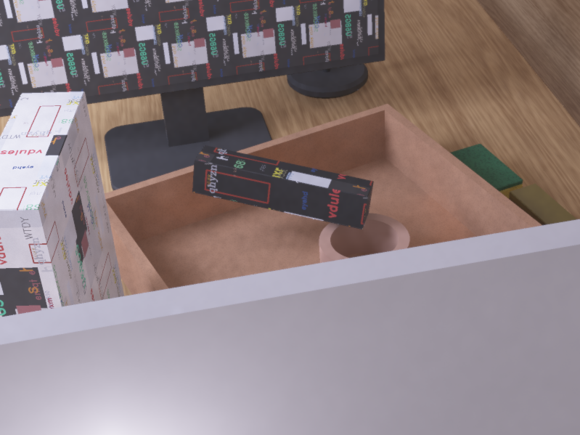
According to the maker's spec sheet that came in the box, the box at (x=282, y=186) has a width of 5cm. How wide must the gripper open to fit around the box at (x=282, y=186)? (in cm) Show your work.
Physical span ≈ 5.0 cm (your figure)
There's nothing to calculate: the width is 5.0 cm.
